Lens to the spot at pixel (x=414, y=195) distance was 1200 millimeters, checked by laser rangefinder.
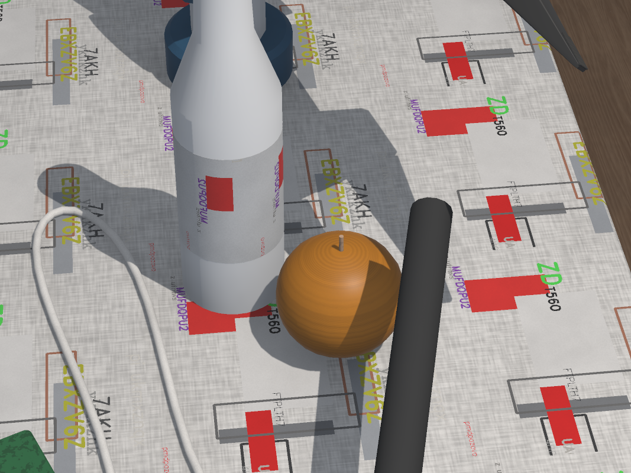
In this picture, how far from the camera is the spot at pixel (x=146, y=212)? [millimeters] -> It's 1187 millimeters away.
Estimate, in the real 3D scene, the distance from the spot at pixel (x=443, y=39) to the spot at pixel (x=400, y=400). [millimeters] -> It comes to 490 millimeters.
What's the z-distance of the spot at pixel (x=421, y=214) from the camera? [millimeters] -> The depth is 981 millimeters.
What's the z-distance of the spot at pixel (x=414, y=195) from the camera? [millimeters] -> It's 1200 millimeters away.
